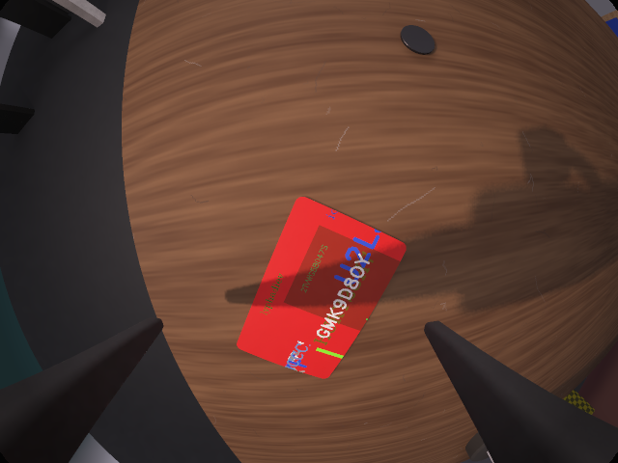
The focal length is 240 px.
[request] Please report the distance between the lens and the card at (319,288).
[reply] Approx. 10.4 centimetres.
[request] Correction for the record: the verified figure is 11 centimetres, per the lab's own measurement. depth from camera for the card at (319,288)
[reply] 11 centimetres.
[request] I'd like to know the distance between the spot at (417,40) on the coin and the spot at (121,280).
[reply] Approx. 164.8 centimetres.
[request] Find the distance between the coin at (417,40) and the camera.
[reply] Approx. 8.5 centimetres.
